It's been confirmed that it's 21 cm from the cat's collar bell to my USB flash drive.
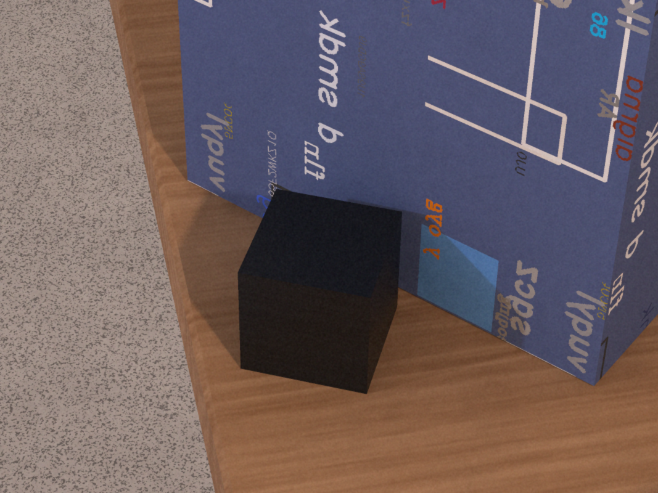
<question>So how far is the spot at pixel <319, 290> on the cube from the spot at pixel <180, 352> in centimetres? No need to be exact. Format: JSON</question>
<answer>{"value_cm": 131}</answer>
